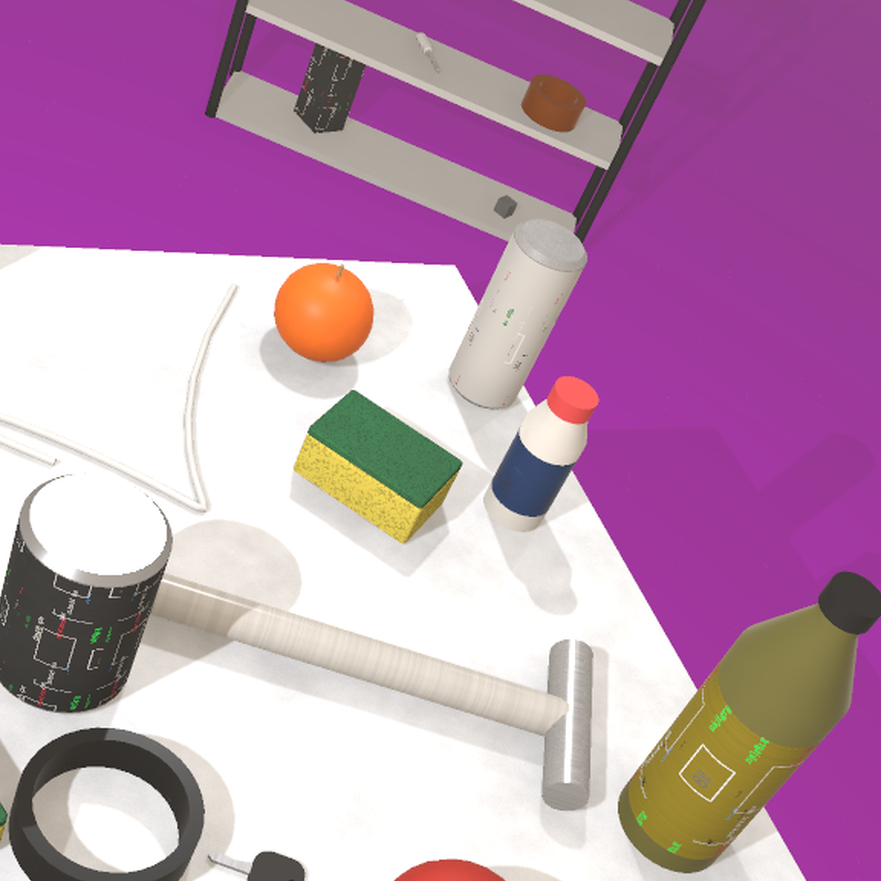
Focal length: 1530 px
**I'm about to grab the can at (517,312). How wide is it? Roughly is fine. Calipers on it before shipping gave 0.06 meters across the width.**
0.06 meters.

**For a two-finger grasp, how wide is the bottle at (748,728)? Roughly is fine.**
0.08 meters.

